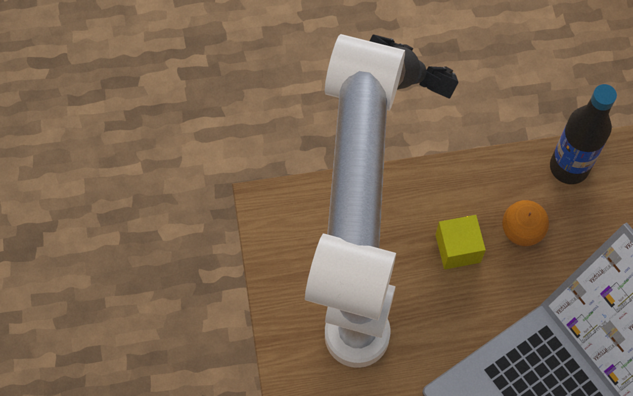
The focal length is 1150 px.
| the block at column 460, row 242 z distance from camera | 63.5 inches |
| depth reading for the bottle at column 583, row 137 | 61.8 inches |
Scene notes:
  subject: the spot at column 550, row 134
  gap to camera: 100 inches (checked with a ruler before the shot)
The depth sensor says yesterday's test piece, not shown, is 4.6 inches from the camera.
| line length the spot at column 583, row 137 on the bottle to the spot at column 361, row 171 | 19.6 inches |
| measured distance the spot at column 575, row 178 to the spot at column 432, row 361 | 13.4 inches |
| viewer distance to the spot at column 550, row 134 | 100 inches |
